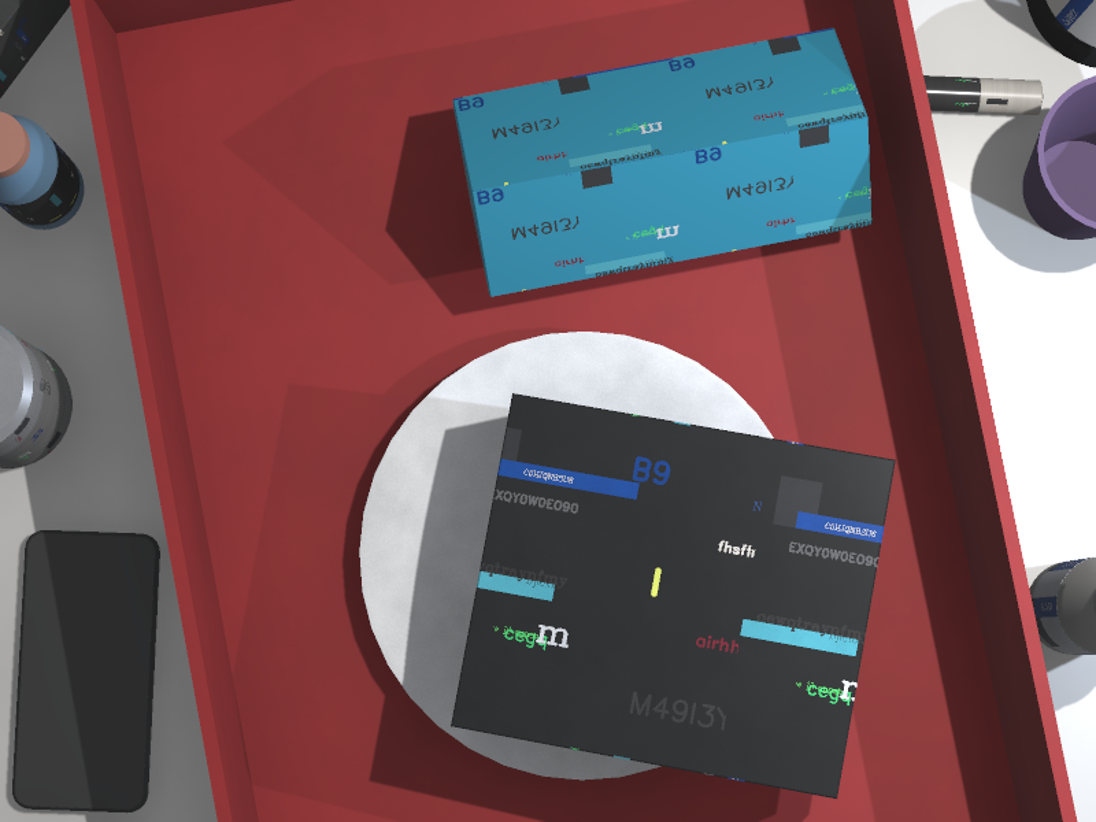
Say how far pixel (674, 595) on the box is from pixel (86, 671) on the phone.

0.32 m

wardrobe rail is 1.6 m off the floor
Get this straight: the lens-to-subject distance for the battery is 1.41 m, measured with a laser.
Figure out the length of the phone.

0.14 m

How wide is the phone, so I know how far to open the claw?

0.07 m

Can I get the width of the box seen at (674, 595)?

0.19 m

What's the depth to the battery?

1.41 m

